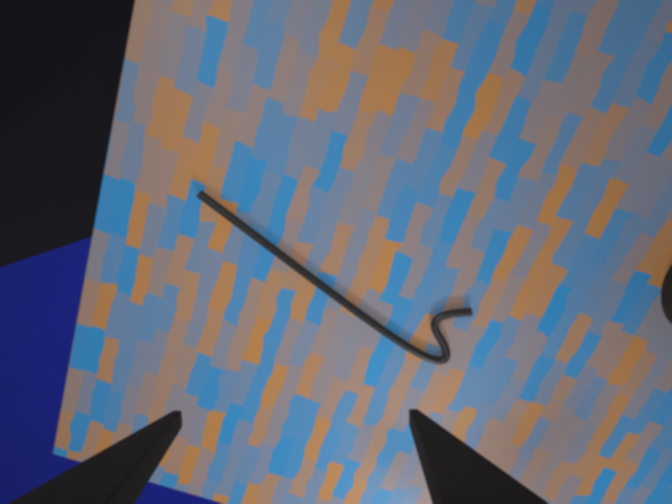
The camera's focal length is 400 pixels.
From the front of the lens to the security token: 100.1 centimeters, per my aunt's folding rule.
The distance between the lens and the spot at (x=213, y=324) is 33.4 centimeters.
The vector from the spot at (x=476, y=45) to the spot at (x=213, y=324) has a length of 29.4 centimeters.
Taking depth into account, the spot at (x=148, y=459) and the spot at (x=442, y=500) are 8.2 centimeters apart.
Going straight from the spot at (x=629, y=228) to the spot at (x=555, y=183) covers 7 centimeters.
